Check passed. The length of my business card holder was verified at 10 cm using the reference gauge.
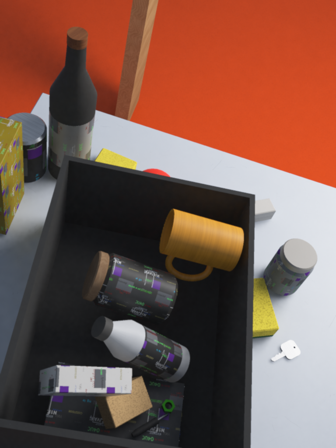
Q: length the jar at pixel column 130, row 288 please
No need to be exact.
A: I'd put the jar at pixel column 130, row 288 at 14 cm.
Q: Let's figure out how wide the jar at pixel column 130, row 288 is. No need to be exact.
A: It measures about 8 cm.
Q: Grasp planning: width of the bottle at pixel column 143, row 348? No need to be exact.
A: I'd say 5 cm.
